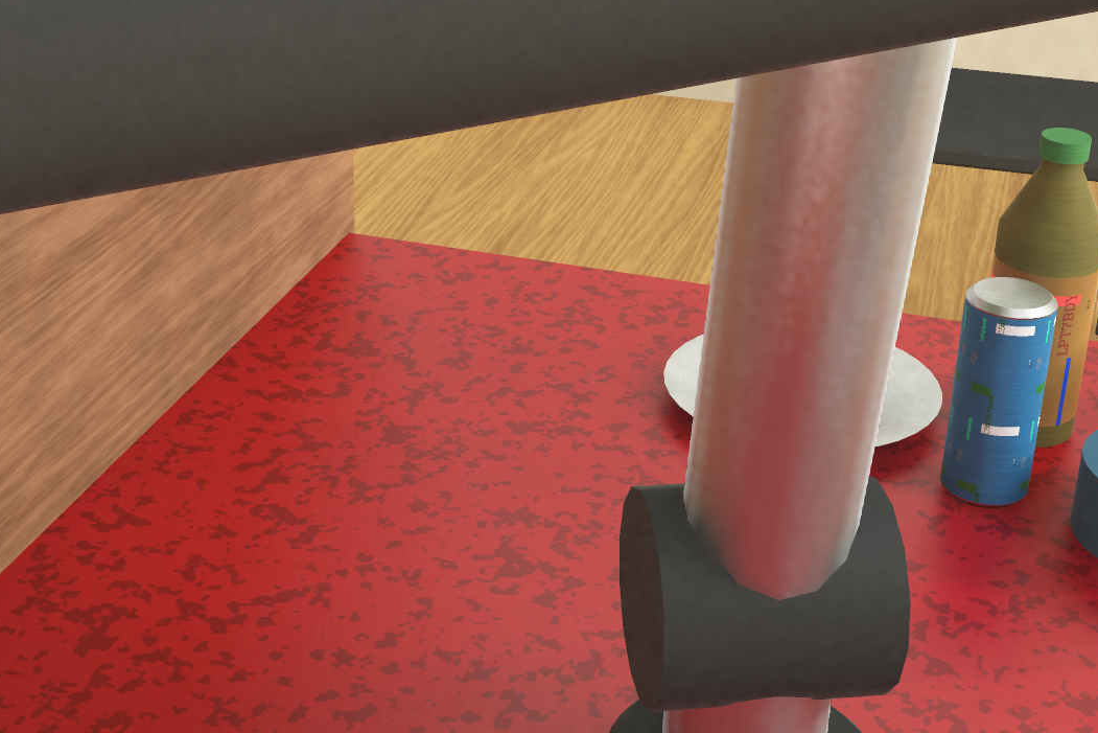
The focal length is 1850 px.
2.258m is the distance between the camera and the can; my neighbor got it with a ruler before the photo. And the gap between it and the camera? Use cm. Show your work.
Depth ≈ 225.8 cm (as stated)
Answer: 225.8 cm
